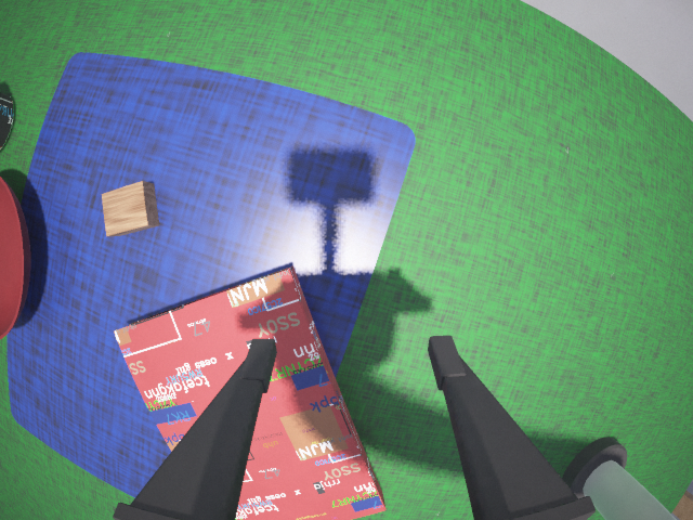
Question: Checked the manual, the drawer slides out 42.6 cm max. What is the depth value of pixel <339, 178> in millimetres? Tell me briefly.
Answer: Somewhere near 252 millimeters.

